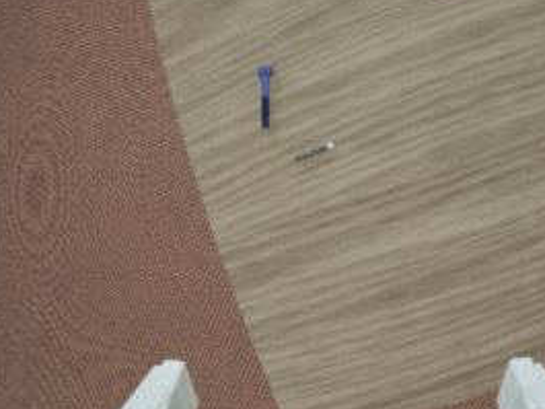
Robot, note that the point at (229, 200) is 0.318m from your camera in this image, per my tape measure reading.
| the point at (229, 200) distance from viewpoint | 0.318m |
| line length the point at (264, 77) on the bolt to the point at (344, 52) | 0.06m |
